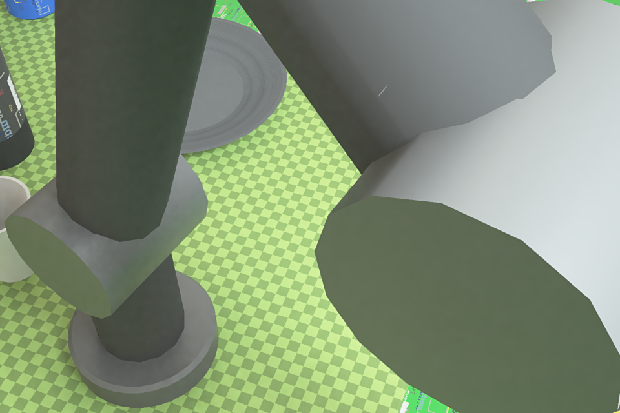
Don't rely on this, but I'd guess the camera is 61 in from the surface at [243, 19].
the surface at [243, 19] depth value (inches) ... 96.4
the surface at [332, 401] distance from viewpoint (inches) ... 26.6
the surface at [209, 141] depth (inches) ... 33.7
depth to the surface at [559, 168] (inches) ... 8.1
